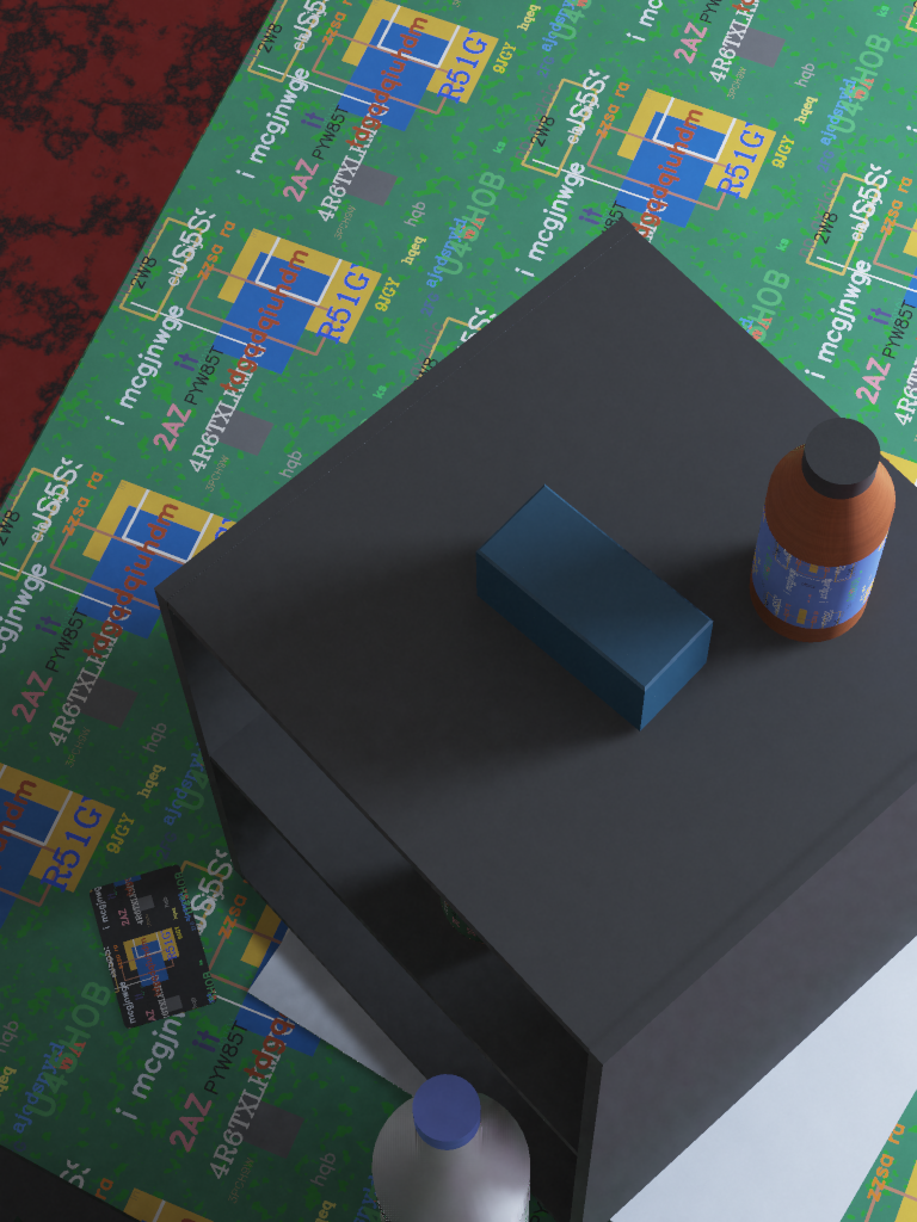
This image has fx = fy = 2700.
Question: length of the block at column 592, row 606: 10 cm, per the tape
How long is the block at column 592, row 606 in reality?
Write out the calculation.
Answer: Real size ≈ 10.0 cm (given)
So the length is 10.0 cm.
